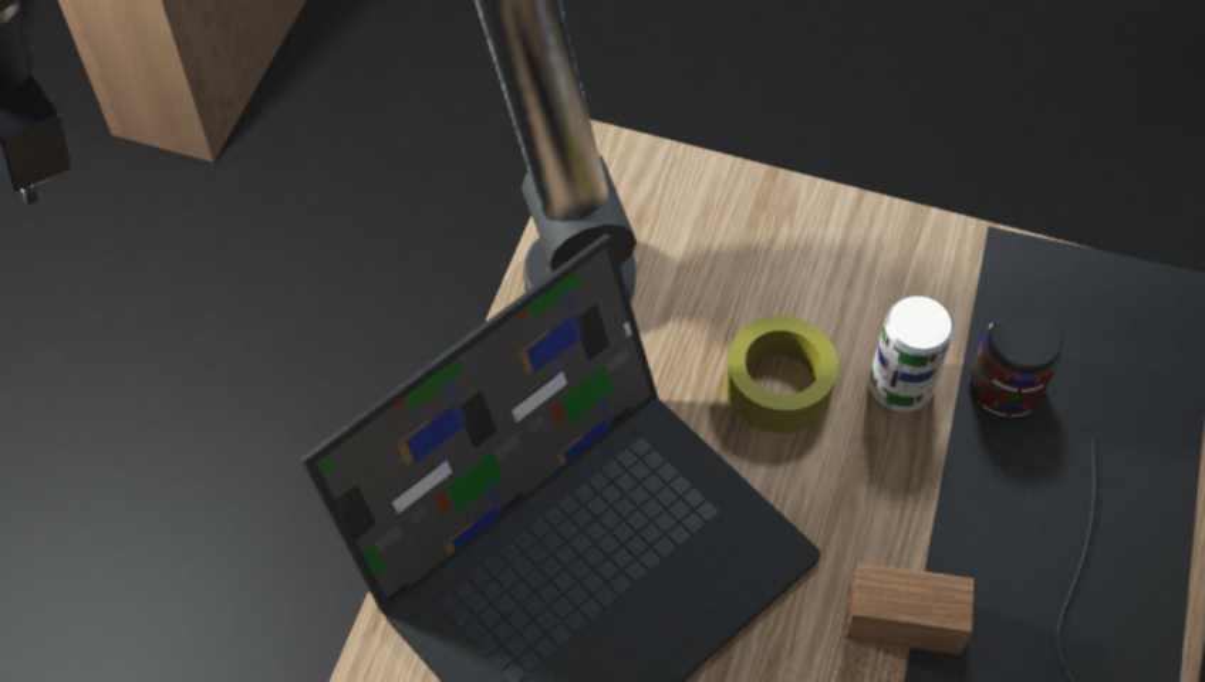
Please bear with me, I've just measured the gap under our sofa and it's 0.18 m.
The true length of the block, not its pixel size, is 0.11 m.
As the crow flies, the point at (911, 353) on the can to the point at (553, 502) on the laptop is 0.37 m.
